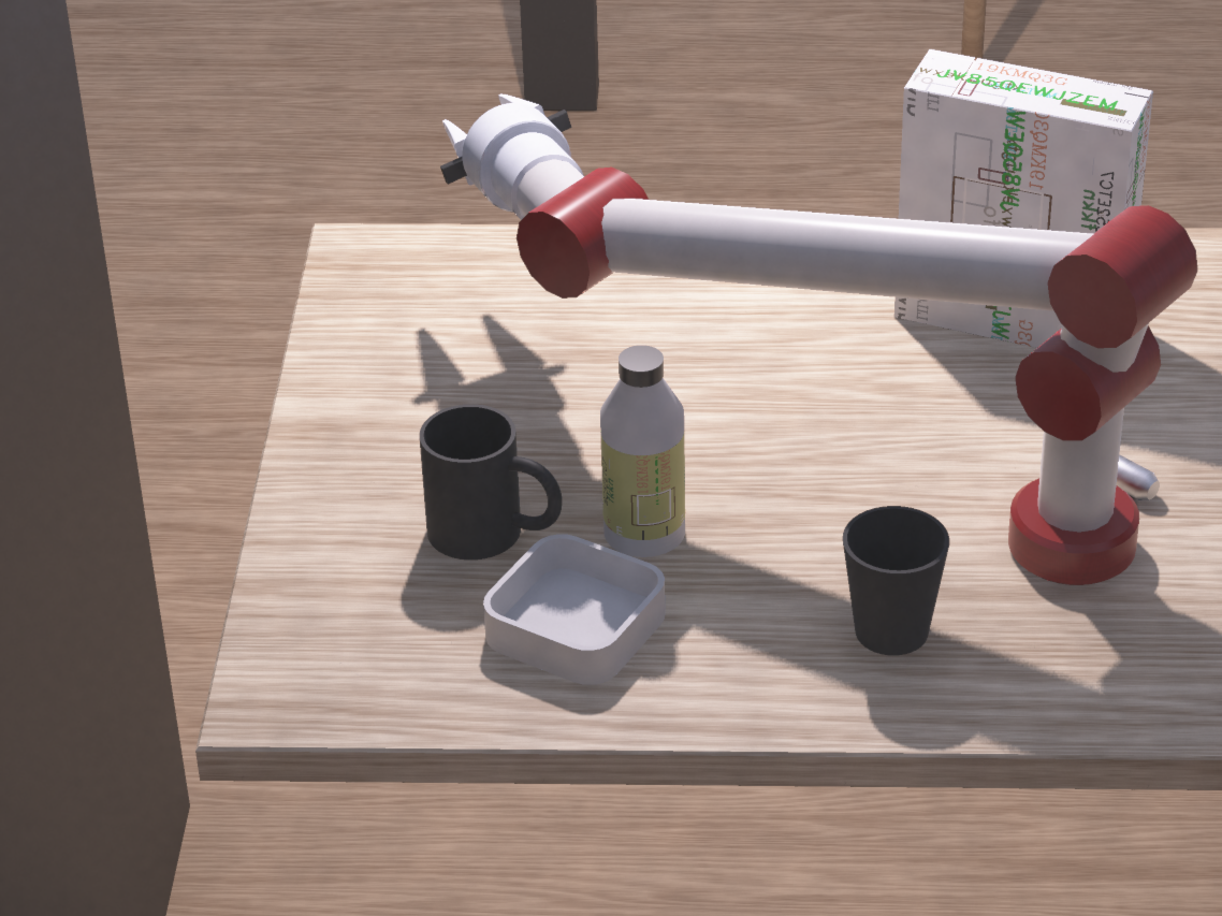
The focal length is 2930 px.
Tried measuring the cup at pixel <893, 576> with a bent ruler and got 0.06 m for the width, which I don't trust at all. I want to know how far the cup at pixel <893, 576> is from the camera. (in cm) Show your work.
Real size ≈ 5.9 cm
Edge pixels: (848, 580), (941, 580)
Apparent size = 941 - 848 = 93 px
Distance = focal length · real size / apparent size = 2930 · 5.9 / 93 = 185.9 cm
